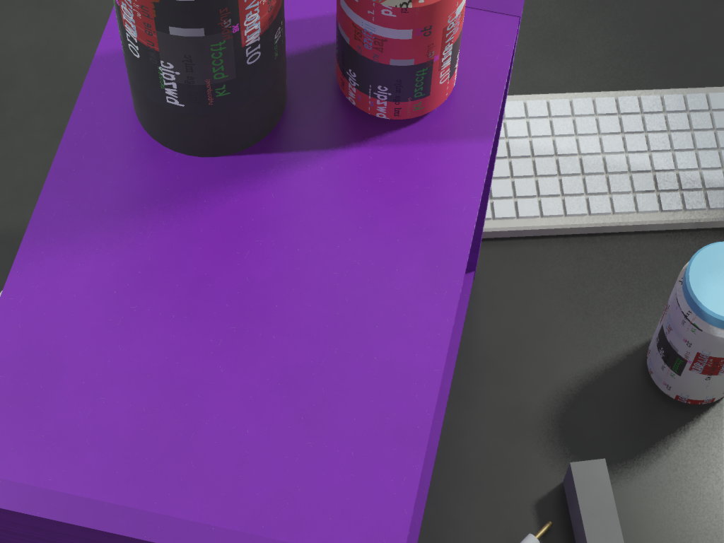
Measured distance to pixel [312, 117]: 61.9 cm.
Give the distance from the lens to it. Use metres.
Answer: 0.619
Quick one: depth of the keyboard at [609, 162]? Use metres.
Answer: 0.879
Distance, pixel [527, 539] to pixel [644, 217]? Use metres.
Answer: 0.21
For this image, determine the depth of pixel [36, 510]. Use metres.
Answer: 0.532
